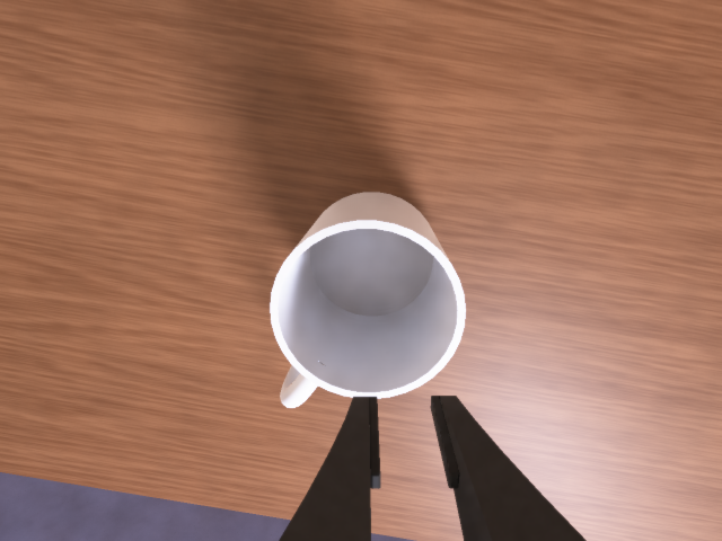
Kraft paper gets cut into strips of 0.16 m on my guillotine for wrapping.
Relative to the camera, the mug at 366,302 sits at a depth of 0.23 m.
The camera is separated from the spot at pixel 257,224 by 0.22 m.
